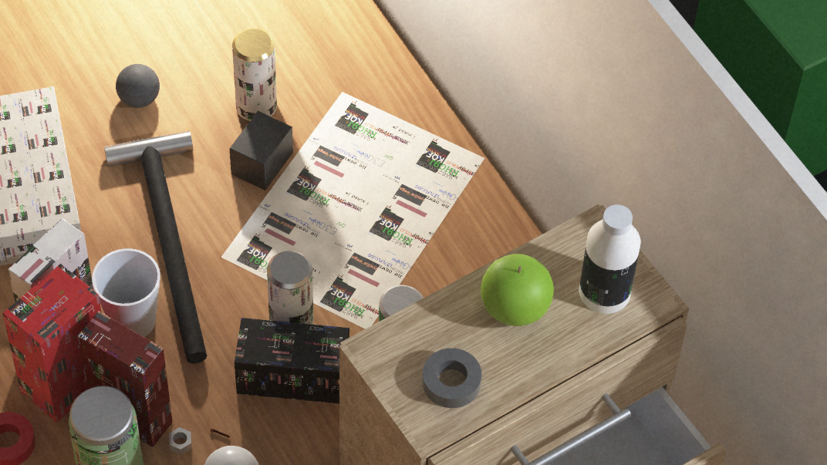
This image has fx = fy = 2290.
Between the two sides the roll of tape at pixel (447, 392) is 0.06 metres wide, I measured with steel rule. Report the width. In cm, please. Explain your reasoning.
Actual span = 6.0 cm (as stated)
Answer: 6.0 cm
